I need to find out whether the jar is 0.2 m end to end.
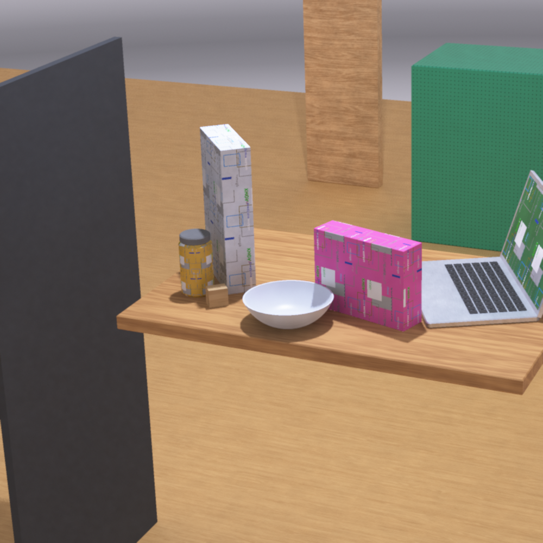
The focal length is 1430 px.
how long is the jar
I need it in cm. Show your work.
Depth ≈ 288.0 cm
Opposite edges: (194, 228), (198, 297)
Size in the image = √((198 − 194)² + (297 − 228)²) = 69 px
Real size = depth × size in the image ÷ focal length = 288.0 × 69 ÷ 1430 = 13.9 cm
